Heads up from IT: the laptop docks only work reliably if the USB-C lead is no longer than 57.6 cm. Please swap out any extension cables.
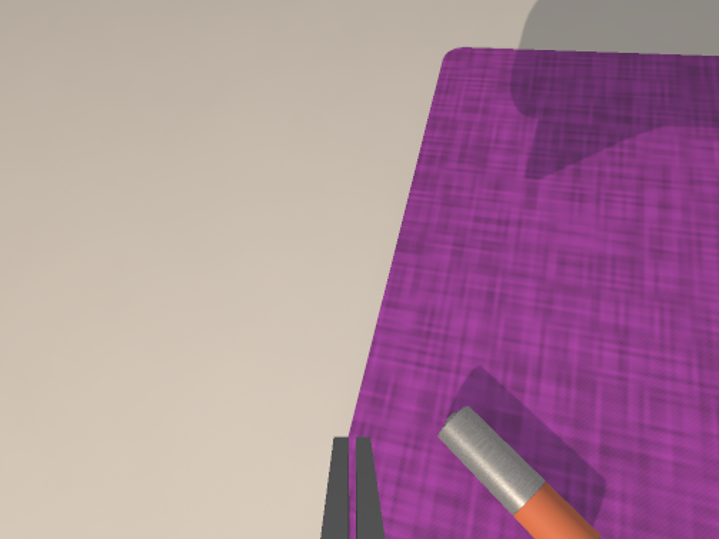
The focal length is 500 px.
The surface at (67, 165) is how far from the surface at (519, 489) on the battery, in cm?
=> Around 26.2 cm.
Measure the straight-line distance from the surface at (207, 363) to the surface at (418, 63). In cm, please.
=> Around 18.3 cm.
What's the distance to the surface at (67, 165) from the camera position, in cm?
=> Around 26.2 cm.
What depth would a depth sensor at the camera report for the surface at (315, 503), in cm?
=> Around 16.8 cm.
